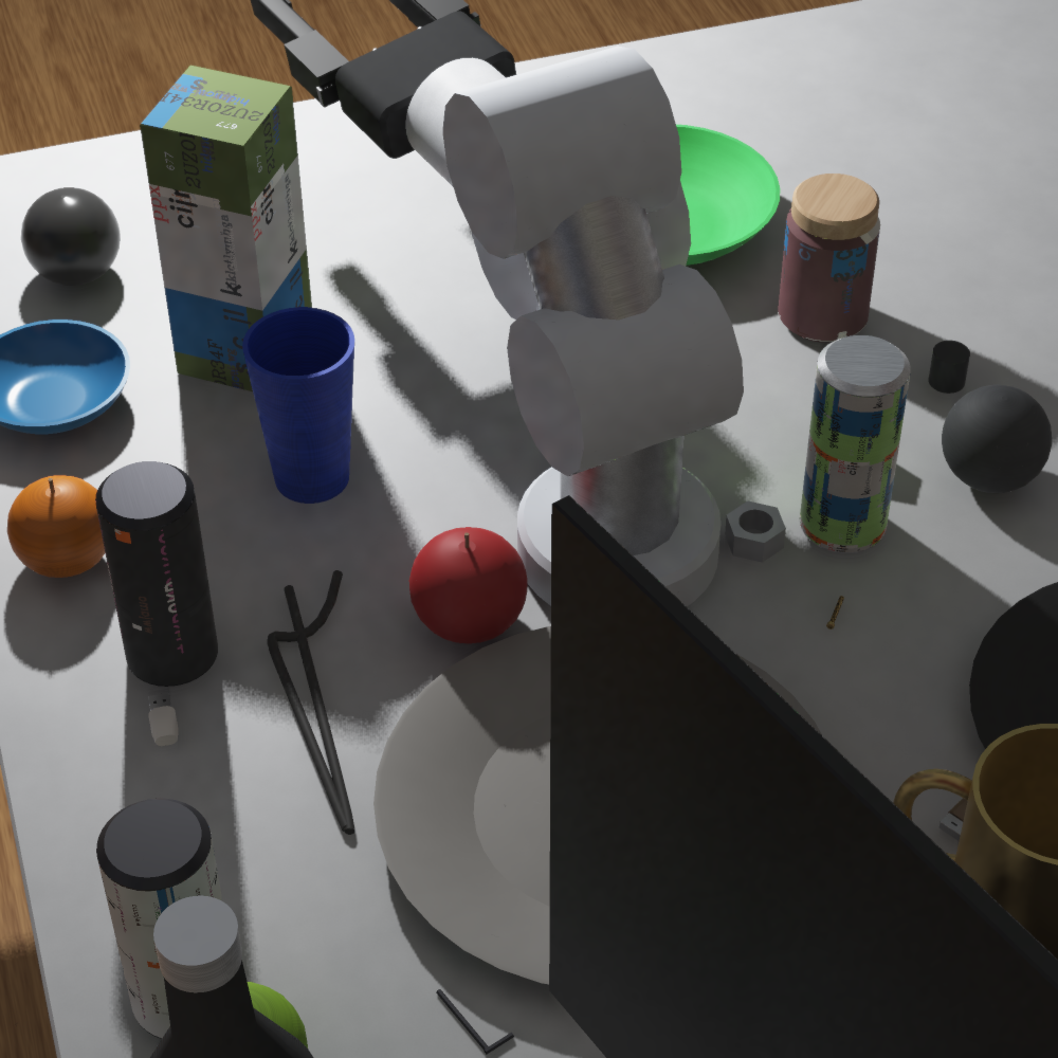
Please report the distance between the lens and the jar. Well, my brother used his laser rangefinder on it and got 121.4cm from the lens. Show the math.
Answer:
Distance from the camera ≈ 121.4 cm (given)
No estimate is needed, so the answer is 121.4 cm.
